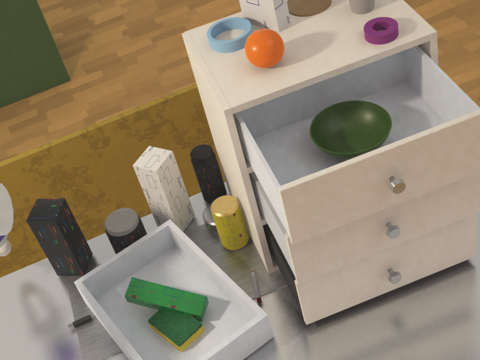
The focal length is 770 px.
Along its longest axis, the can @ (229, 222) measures 13cm.
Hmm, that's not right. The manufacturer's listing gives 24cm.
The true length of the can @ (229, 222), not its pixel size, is 24cm.
